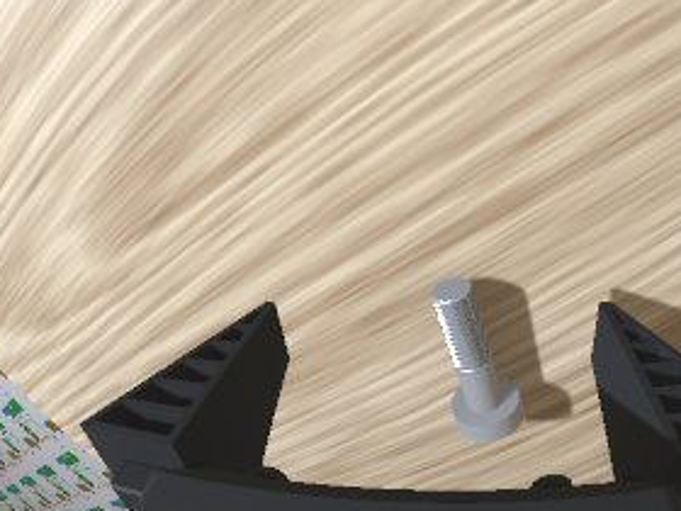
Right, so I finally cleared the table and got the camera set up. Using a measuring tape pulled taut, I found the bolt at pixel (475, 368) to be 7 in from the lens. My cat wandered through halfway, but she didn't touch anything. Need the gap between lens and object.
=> 7 in
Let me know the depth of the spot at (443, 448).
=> ~9.2 in
